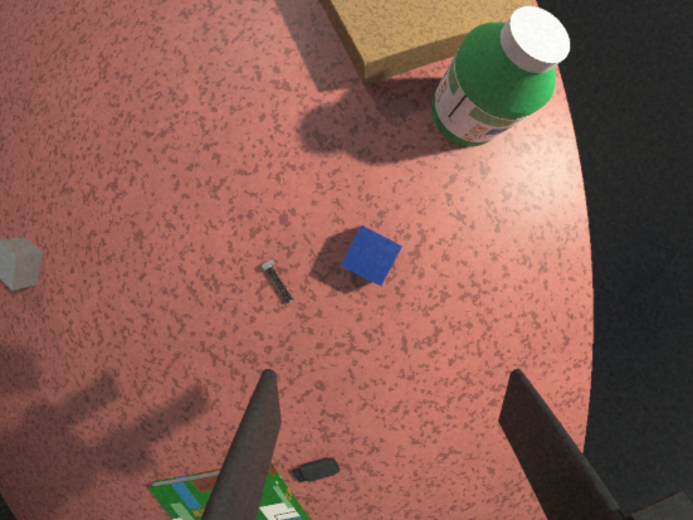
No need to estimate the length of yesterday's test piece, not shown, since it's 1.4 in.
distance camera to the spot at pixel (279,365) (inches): 10.3
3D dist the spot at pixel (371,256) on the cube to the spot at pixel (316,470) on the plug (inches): 7.4
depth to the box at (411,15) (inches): 7.7
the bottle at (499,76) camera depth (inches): 5.6
